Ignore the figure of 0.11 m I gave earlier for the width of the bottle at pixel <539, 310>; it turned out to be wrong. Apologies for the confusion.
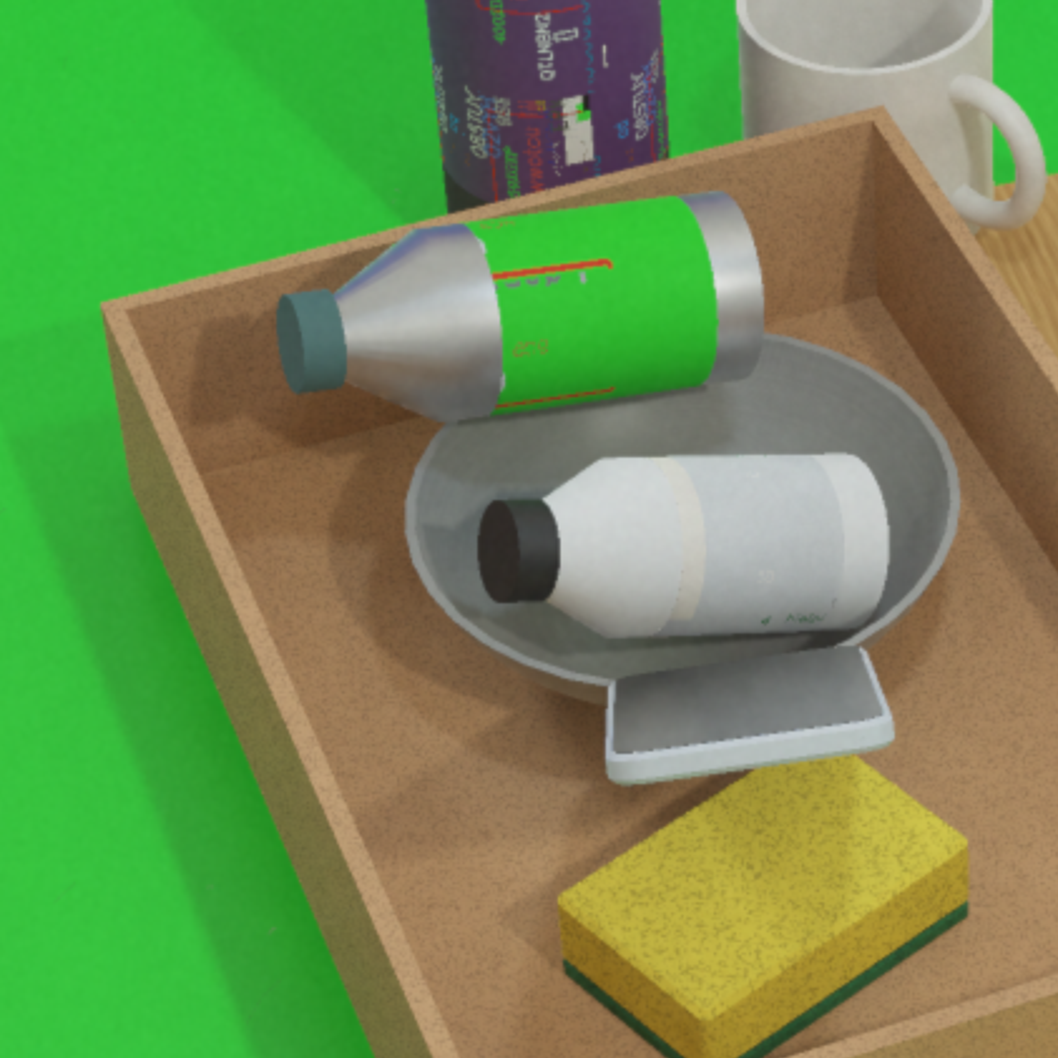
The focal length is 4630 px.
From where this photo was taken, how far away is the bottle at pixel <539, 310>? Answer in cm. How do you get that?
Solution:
Real size ≈ 5.8 cm
Opposite edges: (506, 216), (533, 407)
Size in the image = √((533 - 506)² + (407 - 216)²) = 193 px
Depth = focal length · real size / size in the image = 4630 · 5.8 / 193 = 139.1 cm
